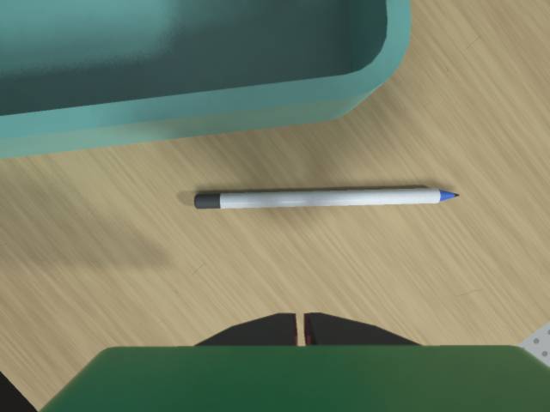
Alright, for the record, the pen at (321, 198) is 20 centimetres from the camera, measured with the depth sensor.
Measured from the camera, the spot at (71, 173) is 21 centimetres away.
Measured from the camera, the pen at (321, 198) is 20 centimetres away.
